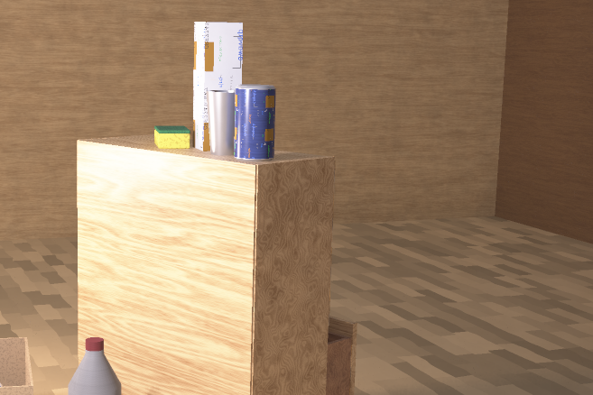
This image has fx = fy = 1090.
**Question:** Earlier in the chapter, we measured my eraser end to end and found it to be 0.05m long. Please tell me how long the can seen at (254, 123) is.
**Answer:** 0.12m or so.

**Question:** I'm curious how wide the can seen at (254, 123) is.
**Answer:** Something like 0.06m.

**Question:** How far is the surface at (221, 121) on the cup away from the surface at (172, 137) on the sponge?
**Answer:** Approximately 0.13m.

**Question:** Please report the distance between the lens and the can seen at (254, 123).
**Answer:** The can seen at (254, 123) sits about 1.76m away.

